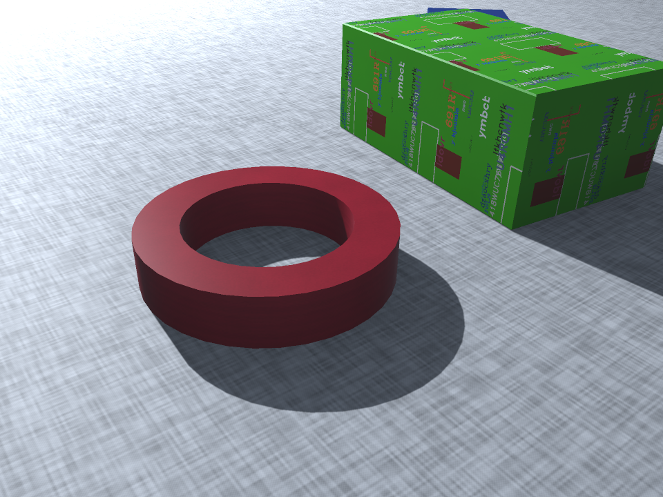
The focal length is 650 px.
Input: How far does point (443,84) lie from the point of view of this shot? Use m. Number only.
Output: 0.345
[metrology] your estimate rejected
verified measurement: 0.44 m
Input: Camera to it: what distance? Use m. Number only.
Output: 0.44
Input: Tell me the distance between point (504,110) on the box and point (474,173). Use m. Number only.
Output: 0.053
